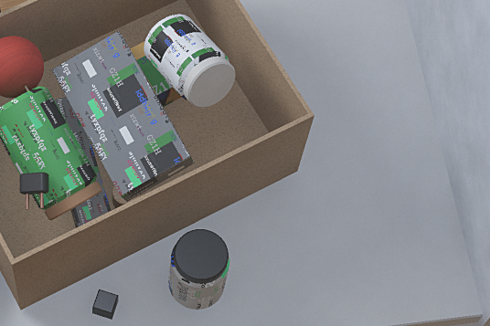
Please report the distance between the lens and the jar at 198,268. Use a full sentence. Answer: The depth of the jar at 198,268 is 164 centimetres.
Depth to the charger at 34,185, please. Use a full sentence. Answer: The charger at 34,185 has a depth from the camera of 165 centimetres.
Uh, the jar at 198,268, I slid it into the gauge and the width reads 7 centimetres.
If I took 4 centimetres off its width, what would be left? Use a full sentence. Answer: That comes to 3 centimetres.
